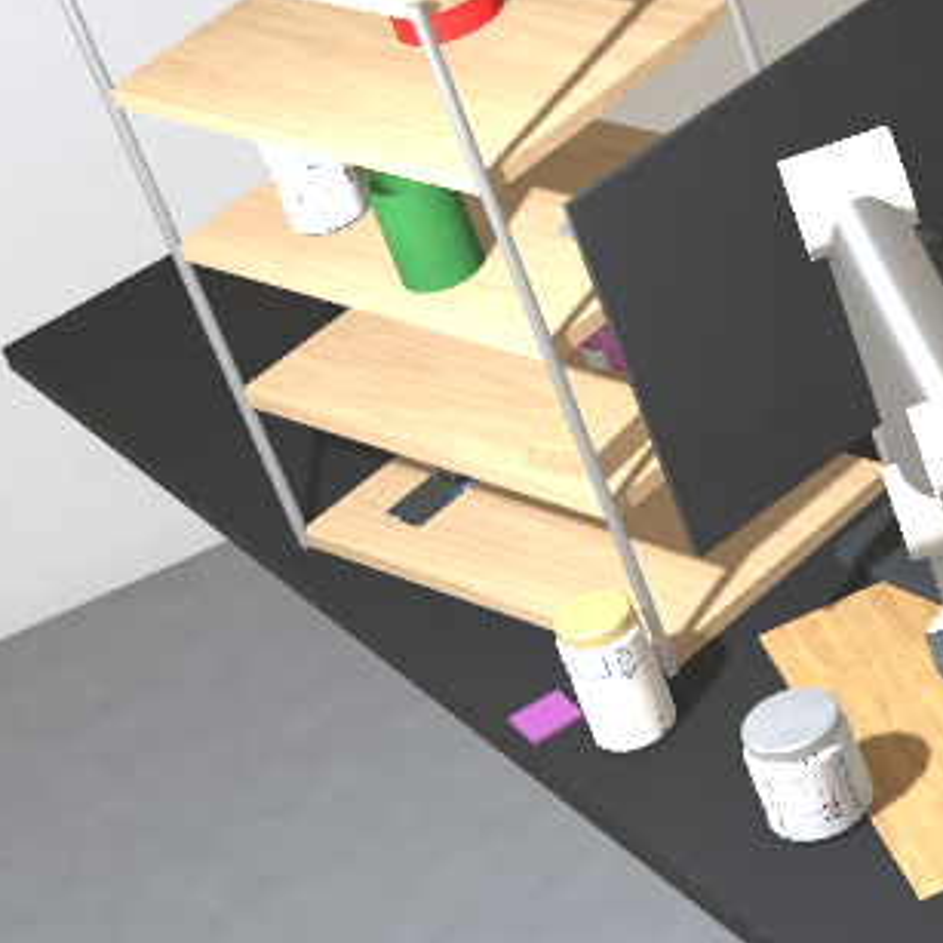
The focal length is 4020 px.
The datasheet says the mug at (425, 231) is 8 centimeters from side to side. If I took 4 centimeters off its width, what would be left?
4 centimeters.
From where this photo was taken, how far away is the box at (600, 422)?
379 centimeters.
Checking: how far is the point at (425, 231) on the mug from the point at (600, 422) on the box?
24 centimeters.
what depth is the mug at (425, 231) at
374 centimeters.
